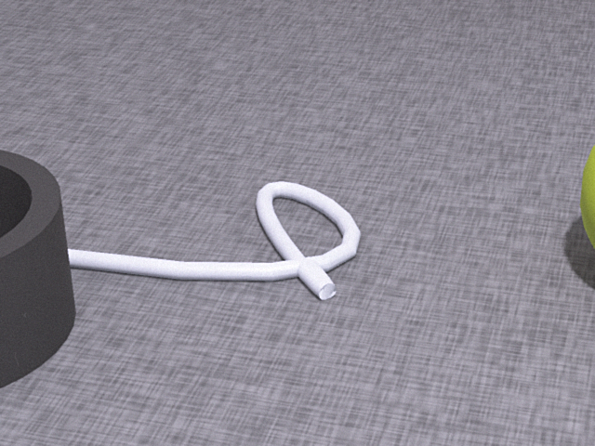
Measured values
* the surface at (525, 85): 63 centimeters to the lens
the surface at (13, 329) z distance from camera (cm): 42.1
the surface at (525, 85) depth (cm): 63
